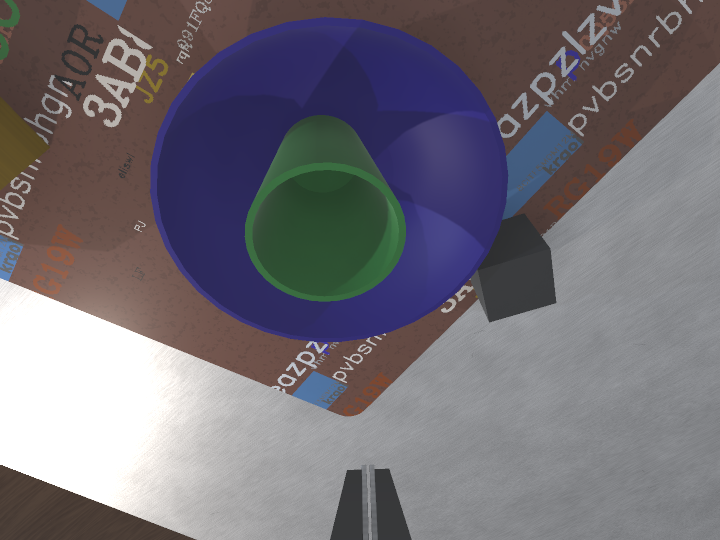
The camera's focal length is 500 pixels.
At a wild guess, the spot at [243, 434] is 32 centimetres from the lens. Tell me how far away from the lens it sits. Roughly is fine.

Approximately 41 centimetres.

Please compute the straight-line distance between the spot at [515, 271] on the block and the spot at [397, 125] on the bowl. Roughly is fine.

Approximately 11 centimetres.

